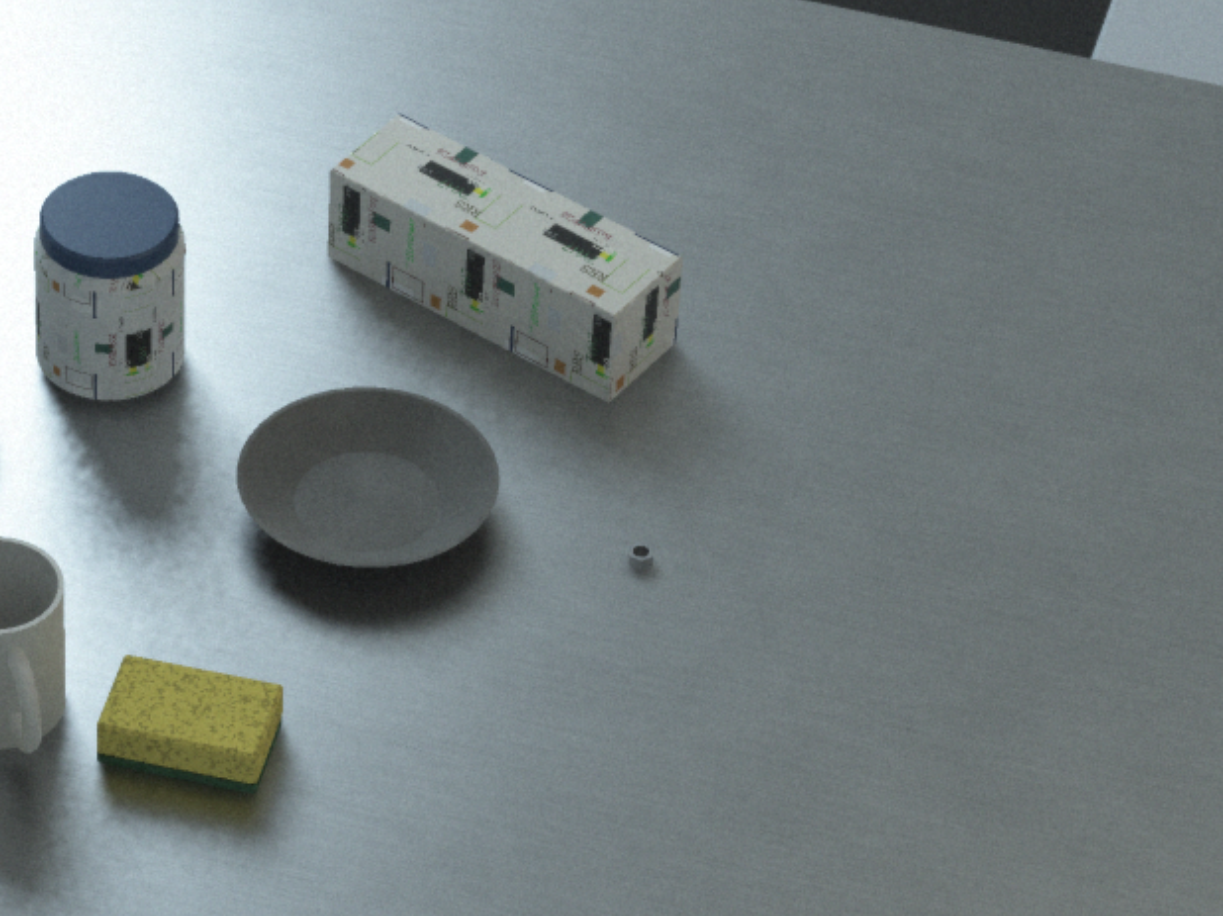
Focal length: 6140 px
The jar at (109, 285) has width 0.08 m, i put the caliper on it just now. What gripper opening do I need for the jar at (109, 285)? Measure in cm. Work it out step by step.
True span = 8.0 cm (your figure)
There's nothing to calculate: the width is 8.0 cm.
